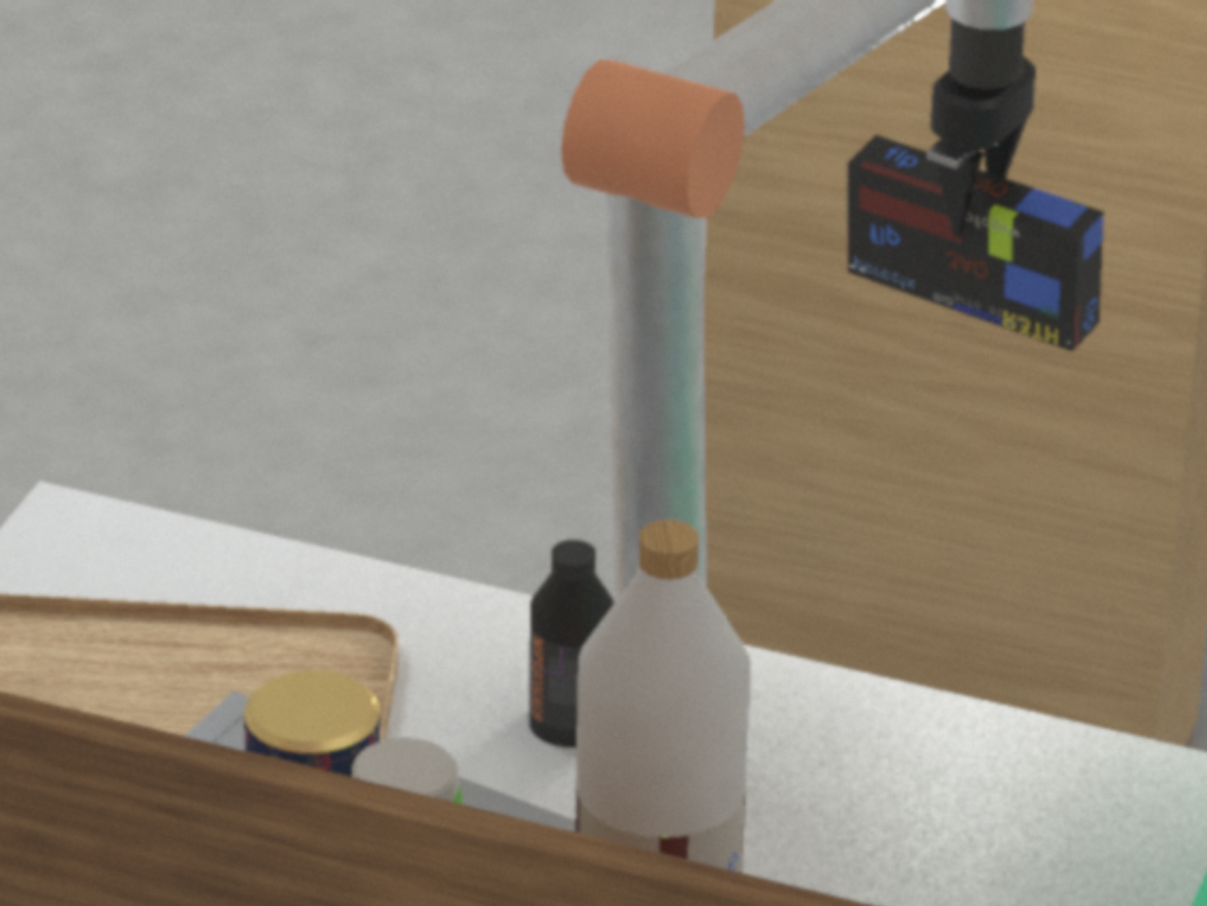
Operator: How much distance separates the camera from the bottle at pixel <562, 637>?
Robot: 11.1 feet.
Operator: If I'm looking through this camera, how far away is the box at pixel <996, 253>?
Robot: 11.2 feet.
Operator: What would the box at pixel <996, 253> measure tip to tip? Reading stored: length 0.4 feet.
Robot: 0.4 feet.
